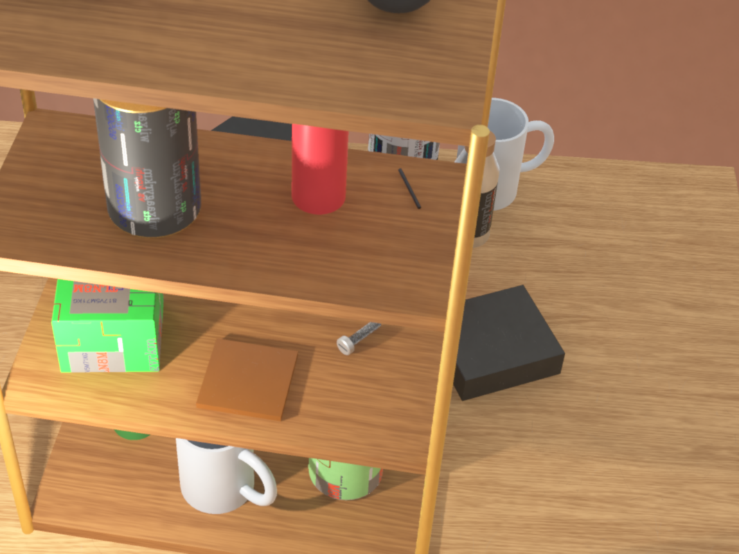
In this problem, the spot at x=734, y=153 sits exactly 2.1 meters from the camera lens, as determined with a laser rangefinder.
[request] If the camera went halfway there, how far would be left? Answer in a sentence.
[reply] That comes to 1.05 meters.
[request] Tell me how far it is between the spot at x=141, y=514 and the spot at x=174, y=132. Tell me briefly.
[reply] Straight line: 0.354 meters.
